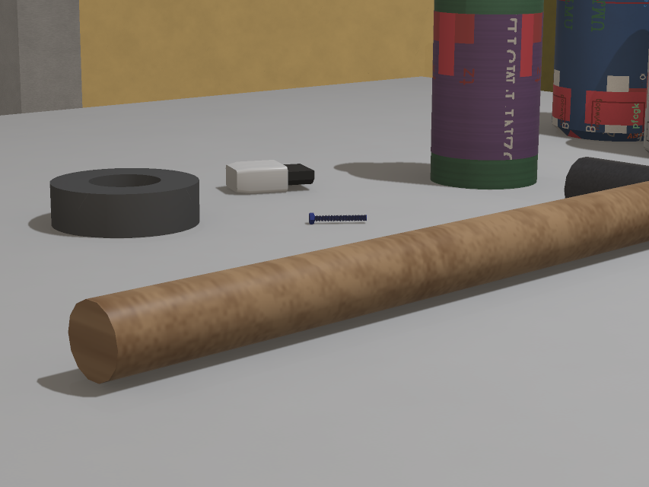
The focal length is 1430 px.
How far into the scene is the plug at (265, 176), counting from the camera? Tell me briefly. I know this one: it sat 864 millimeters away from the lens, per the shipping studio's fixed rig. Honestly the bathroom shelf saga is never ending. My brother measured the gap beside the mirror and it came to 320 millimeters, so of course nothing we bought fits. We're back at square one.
Depth: 864 millimeters.

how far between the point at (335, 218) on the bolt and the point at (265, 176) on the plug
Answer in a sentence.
It comes to 95 millimeters.

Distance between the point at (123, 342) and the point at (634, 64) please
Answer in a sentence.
It comes to 661 millimeters.

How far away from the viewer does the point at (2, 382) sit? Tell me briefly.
513 millimeters from the camera.

